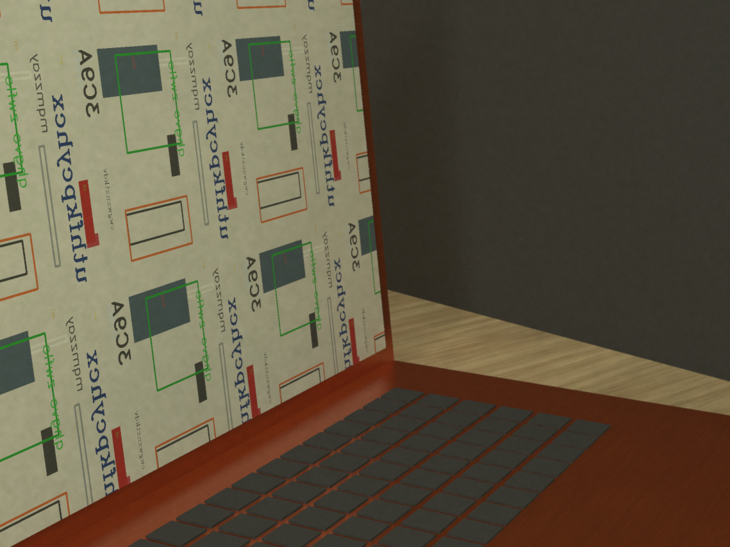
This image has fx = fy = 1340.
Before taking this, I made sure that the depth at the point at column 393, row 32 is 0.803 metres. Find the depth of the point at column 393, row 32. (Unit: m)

0.803 metres.

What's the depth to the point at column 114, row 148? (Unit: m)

0.465 metres.

